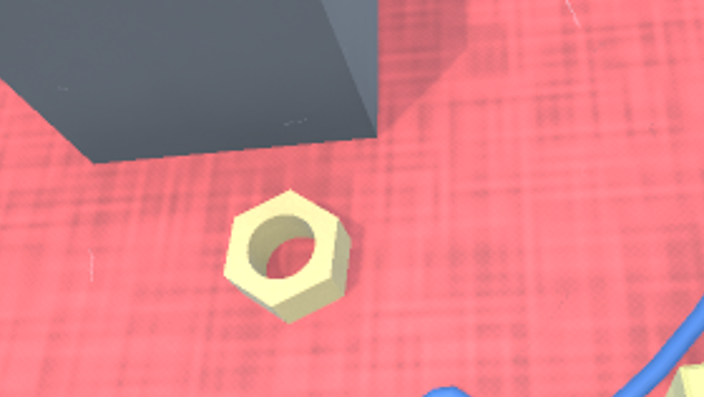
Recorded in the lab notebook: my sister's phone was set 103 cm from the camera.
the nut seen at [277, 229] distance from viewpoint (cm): 20.7
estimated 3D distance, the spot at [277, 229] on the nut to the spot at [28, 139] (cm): 8.6
